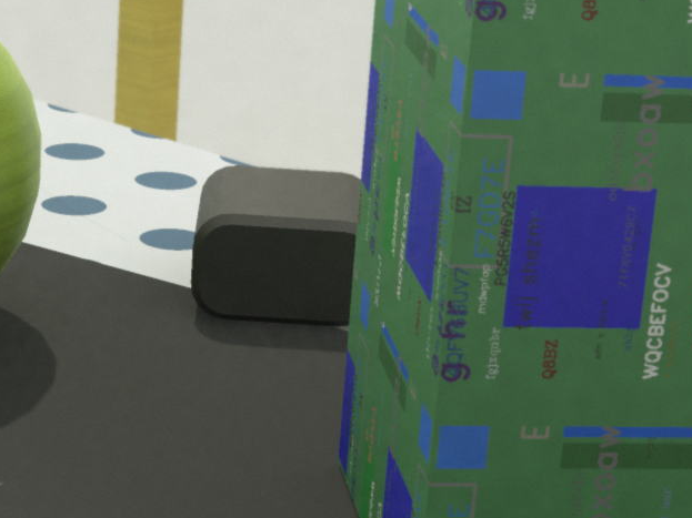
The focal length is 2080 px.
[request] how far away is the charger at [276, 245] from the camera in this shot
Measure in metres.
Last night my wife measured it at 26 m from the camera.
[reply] I think there's been a mix-up: it looks like 0.418 m, not 26 m.
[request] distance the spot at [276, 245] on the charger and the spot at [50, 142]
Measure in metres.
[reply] ~0.139 m.
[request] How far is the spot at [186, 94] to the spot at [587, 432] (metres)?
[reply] ~3.651 m.
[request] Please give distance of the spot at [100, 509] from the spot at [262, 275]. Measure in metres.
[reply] ~0.093 m.
